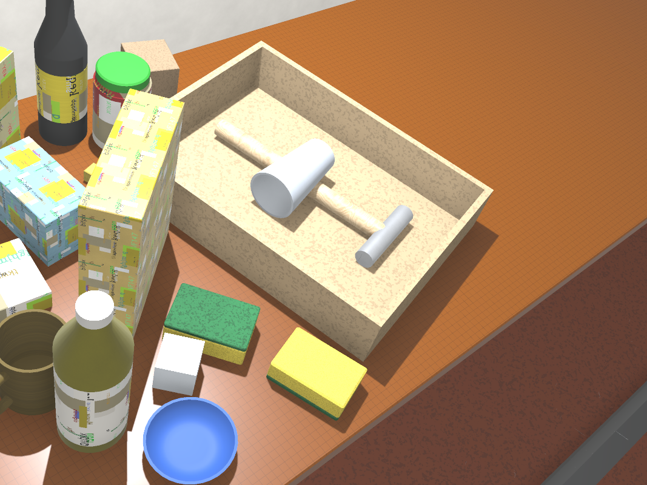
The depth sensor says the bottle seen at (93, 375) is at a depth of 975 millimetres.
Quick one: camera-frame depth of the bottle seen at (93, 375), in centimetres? 97.5 cm
